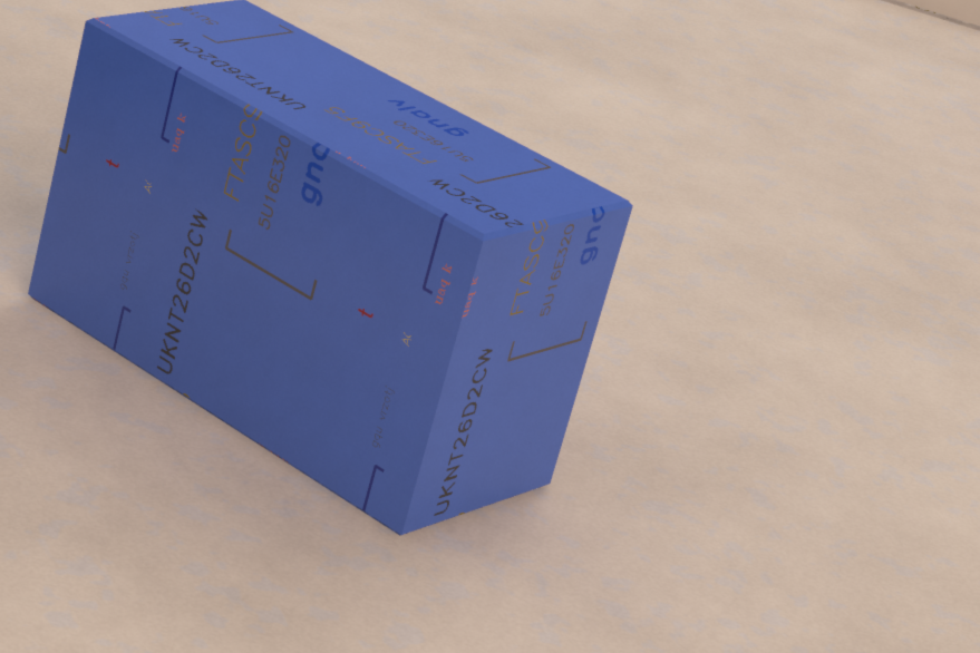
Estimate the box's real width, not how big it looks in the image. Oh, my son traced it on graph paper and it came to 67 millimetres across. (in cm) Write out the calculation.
Actual size ~ 6.7 cm (given)
There's nothing to calculate: the width is 6.7 cm.
